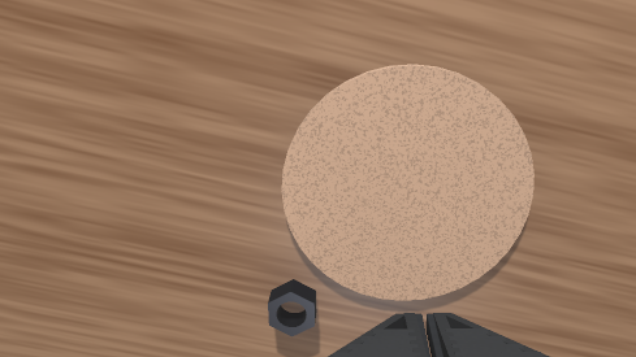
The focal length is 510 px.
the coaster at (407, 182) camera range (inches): 7.8
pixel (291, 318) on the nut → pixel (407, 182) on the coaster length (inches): 3.1
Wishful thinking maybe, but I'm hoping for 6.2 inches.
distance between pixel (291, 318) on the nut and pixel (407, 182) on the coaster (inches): 3.1
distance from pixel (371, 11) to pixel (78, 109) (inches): 4.6
